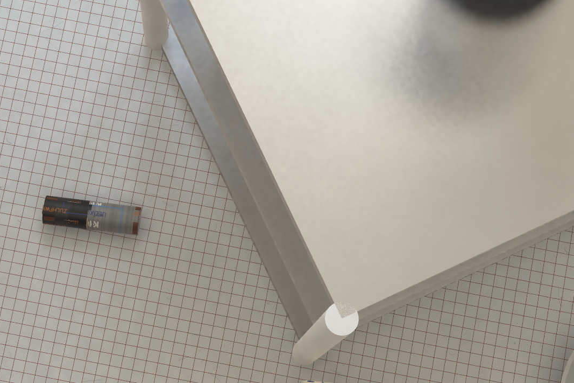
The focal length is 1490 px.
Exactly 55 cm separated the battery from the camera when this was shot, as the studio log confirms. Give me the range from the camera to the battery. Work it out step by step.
Depth = 55.0 cm (given)
Answer: 55.0 cm
